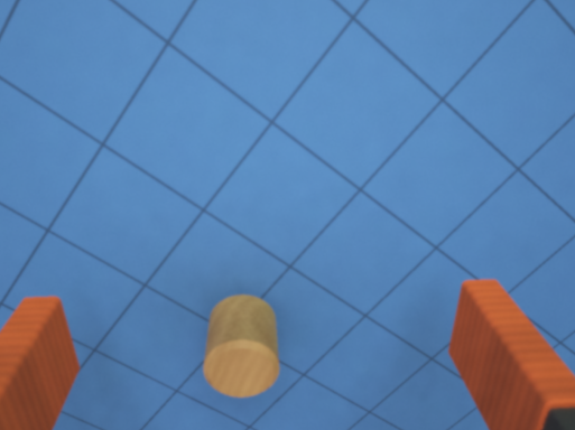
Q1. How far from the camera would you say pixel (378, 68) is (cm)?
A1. Roughly 11.1 cm

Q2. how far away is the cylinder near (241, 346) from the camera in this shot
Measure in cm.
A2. Roughly 11.5 cm

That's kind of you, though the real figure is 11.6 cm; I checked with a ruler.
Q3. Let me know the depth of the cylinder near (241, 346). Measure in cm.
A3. 11.6 cm

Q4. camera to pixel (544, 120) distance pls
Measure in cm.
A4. Roughly 12 cm

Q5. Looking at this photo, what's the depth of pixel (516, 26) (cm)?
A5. Roughly 10.9 cm

